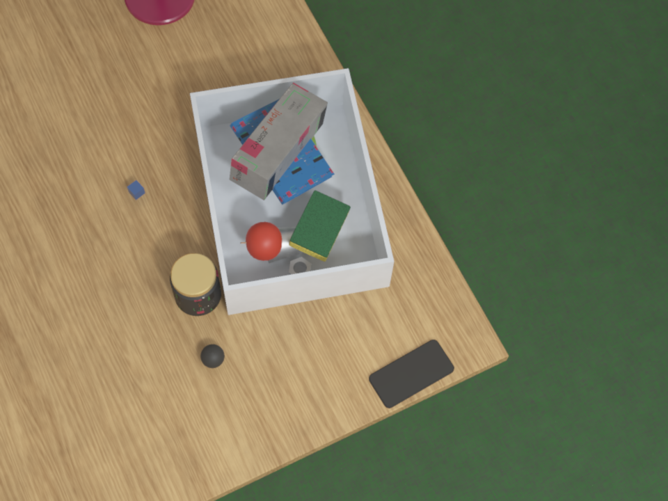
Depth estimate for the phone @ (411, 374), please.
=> 2.07 m
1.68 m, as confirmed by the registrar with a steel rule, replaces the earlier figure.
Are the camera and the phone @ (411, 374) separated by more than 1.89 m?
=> no
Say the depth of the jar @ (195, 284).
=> 1.64 m
